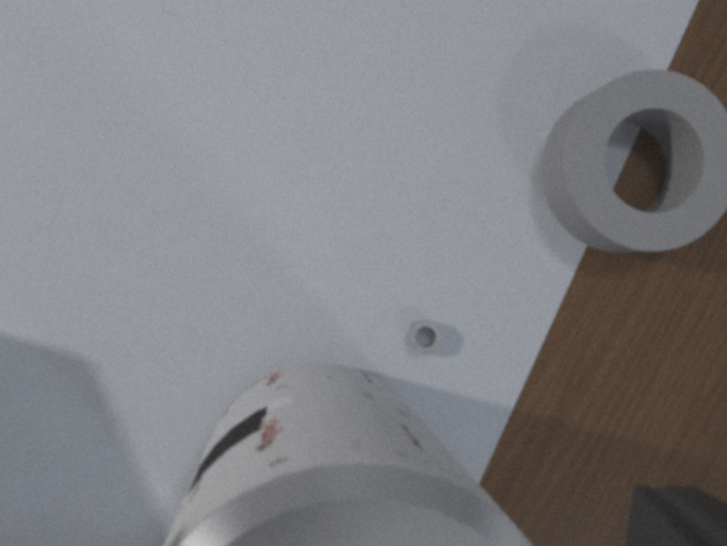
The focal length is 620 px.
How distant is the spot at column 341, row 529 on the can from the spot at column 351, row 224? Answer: 123 mm
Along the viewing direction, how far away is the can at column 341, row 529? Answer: 94 mm
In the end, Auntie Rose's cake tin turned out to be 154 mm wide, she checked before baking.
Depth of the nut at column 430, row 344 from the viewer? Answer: 204 mm
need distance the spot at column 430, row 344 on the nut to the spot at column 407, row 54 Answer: 95 mm
